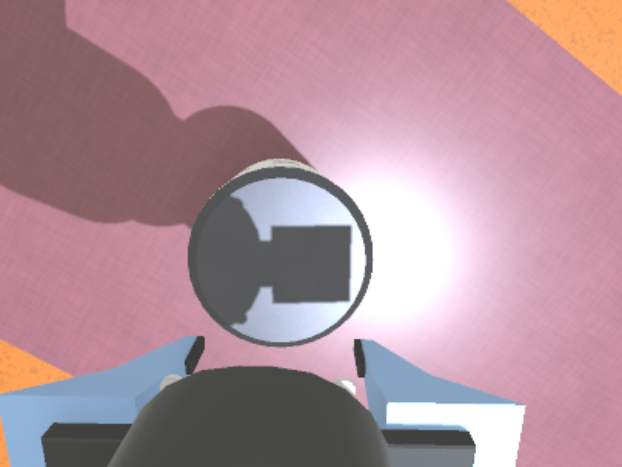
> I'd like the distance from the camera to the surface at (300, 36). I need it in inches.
Approximately 10.8 inches
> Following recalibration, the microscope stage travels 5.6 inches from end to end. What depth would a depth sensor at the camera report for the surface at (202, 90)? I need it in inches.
Approximately 10.8 inches
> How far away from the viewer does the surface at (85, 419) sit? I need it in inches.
Approximately 4 inches
